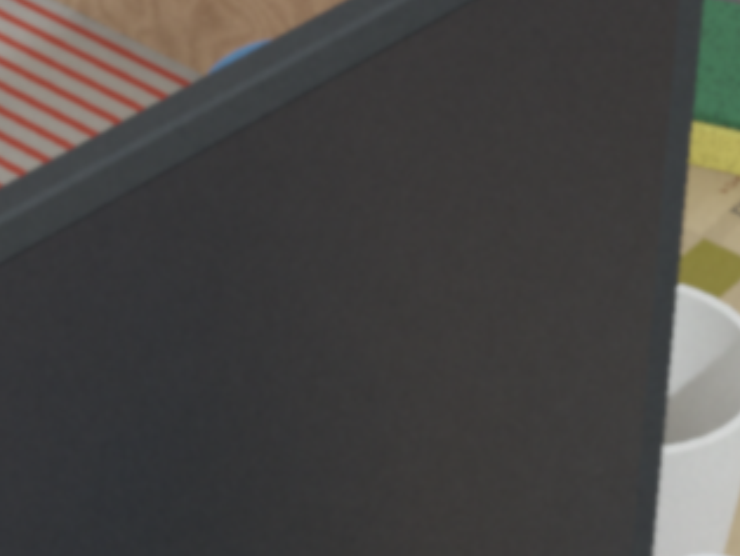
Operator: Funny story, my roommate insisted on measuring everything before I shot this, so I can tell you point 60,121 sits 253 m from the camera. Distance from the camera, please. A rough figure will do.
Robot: That 253 m doesn't fit this picture. I'd estimate 253 cm.
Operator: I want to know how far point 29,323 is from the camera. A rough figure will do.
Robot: 60 cm
